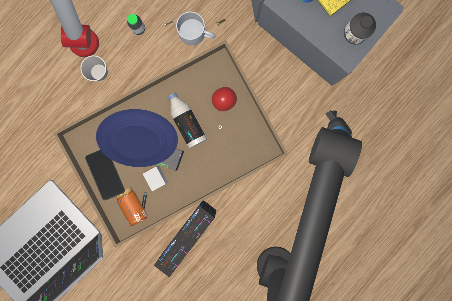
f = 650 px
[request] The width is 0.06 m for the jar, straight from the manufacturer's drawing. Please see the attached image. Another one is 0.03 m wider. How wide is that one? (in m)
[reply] 0.09 m
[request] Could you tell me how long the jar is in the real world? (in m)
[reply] 0.1 m
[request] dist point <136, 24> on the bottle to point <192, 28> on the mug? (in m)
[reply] 0.19 m
